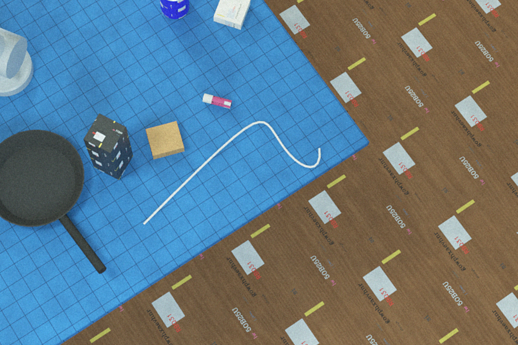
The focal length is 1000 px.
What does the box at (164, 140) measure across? 8 cm
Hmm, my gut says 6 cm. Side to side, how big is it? 8 cm
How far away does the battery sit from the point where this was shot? 246 cm
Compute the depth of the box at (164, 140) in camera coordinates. 241 cm
